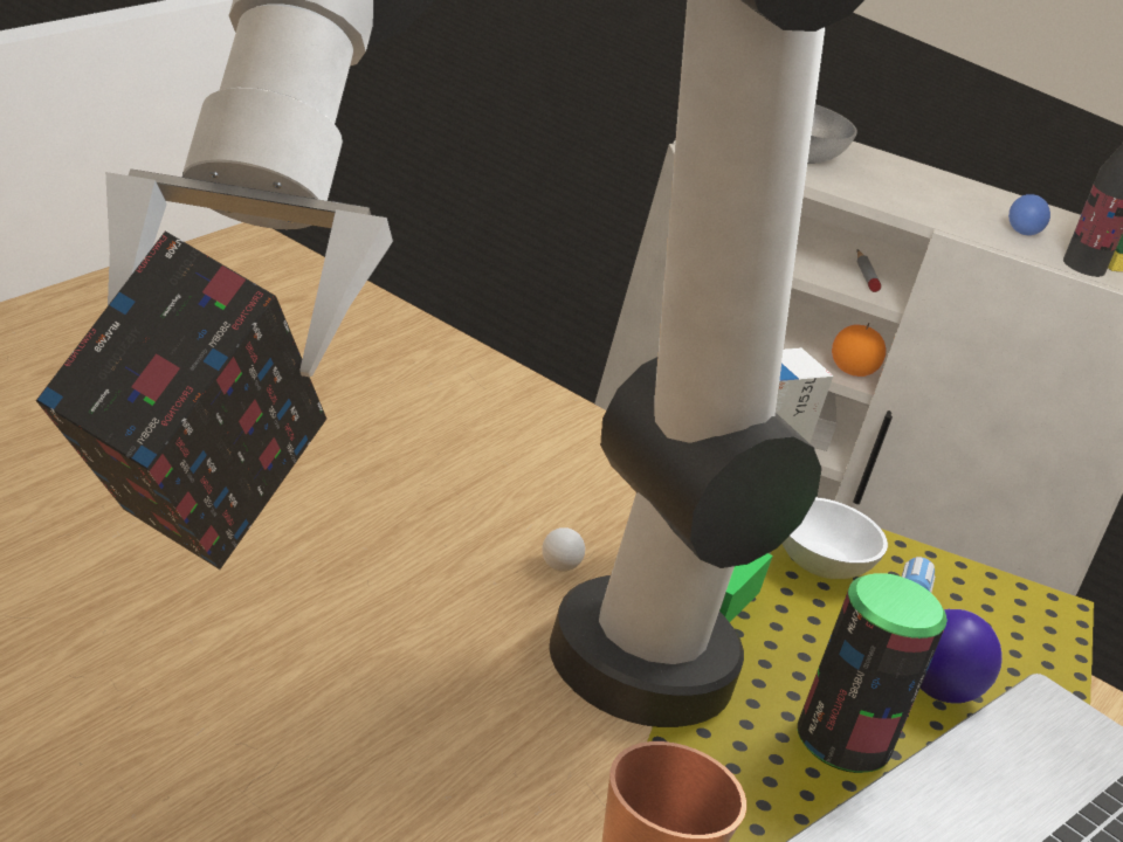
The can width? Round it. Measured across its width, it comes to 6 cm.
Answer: 6 cm
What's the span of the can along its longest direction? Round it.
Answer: 13 cm
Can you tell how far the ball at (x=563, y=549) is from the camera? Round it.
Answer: 129 cm
